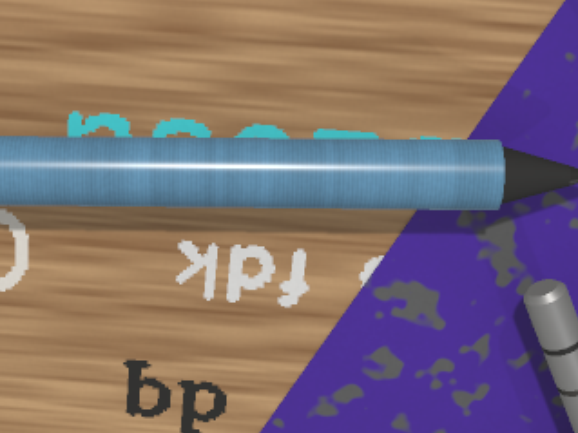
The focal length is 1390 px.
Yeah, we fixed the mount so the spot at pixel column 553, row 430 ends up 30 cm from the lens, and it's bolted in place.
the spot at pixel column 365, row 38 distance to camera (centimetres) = 26
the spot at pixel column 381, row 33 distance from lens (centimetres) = 26
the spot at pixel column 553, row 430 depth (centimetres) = 30
